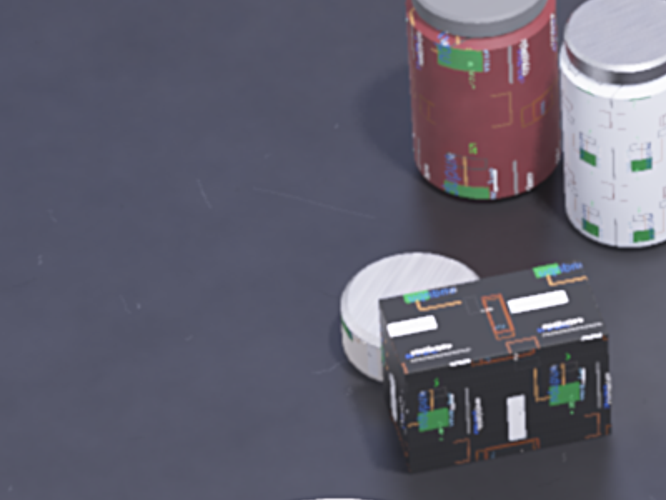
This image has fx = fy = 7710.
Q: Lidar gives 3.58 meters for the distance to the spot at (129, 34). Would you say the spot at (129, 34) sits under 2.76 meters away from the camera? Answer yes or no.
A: no
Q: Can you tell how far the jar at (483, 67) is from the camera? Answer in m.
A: 3.42 meters
